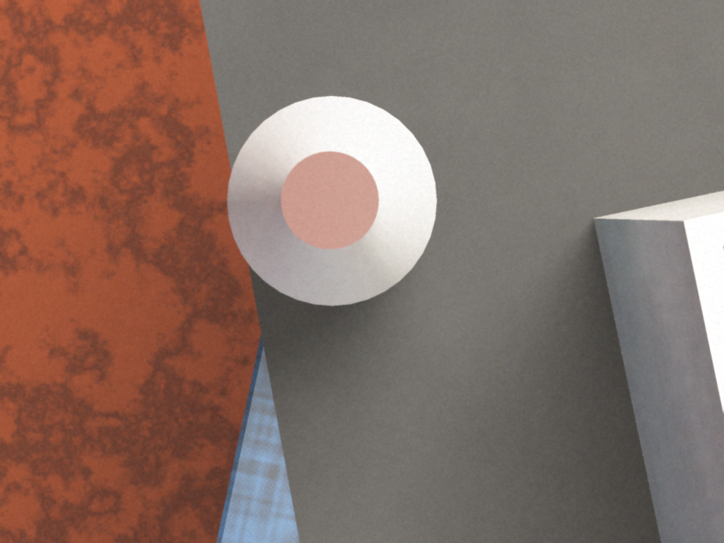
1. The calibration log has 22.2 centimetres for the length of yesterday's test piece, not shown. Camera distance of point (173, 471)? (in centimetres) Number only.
154.9
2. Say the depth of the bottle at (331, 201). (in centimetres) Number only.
61.8
